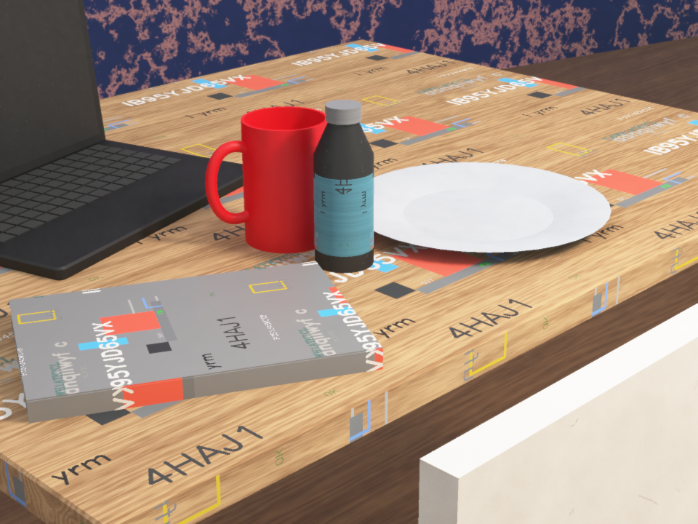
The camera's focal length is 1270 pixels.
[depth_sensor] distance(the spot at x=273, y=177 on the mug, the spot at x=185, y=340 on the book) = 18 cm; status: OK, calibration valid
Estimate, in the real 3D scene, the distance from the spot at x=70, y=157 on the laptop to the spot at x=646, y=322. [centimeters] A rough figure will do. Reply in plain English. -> I get 133 cm.
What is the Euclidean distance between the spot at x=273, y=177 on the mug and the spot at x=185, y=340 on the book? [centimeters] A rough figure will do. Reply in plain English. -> It's 18 cm, as stated.
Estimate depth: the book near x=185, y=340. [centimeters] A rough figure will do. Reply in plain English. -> 75 cm from the camera.
